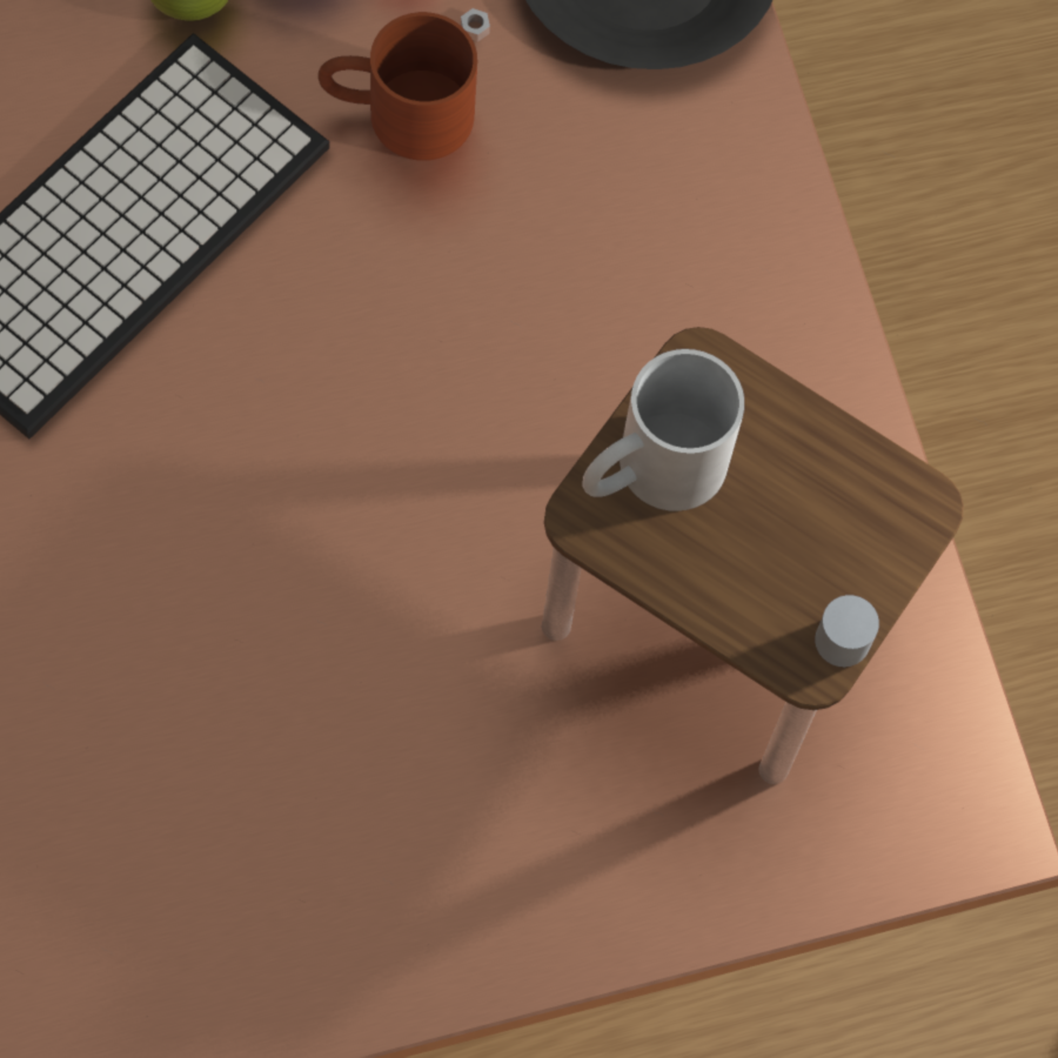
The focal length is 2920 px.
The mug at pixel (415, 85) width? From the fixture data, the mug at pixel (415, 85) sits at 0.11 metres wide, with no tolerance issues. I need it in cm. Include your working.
Physical size = 11.0 cm (from the question)
There's nothing to calculate: the width is 11.0 cm.
